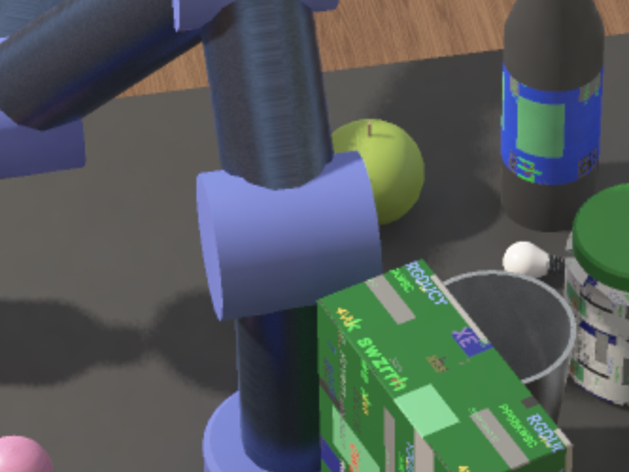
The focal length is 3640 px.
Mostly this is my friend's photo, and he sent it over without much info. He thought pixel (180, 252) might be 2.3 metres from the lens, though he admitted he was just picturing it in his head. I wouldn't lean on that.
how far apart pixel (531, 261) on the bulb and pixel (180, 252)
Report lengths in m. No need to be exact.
Approximately 0.2 metres.

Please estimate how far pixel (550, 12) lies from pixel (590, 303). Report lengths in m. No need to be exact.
approx 0.2 metres

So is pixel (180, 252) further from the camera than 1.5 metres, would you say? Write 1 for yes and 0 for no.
1

